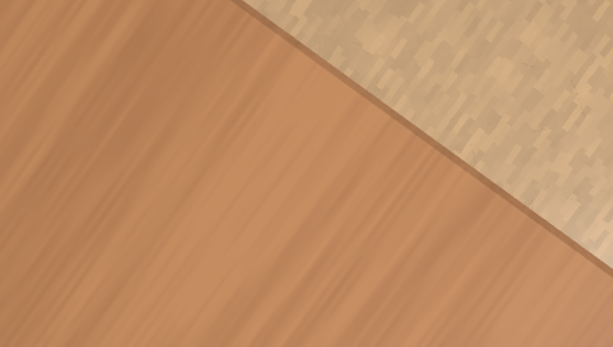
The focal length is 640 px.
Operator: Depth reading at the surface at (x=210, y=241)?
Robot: About 0.155 m from the camera.
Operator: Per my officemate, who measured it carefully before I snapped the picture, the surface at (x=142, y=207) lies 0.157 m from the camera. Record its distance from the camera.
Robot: You said it's 0.157 m.
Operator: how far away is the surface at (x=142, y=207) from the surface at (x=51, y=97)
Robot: It comes to 0.034 m.
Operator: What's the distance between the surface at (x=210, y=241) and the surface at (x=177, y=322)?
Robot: 0.021 m
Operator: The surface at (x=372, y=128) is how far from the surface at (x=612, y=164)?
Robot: Straight line: 0.776 m.
